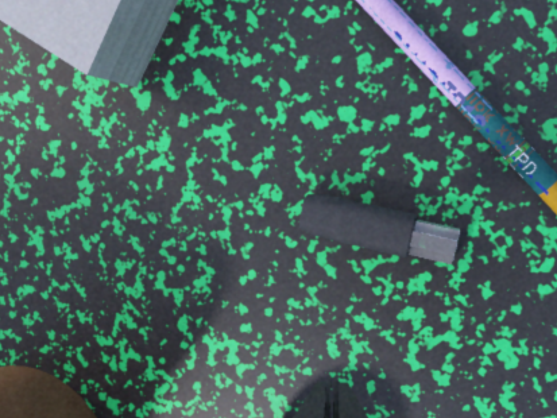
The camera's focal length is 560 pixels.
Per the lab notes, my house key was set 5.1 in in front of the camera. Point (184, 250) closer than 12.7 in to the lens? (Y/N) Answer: Y.
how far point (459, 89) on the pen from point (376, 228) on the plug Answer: 2.1 in.
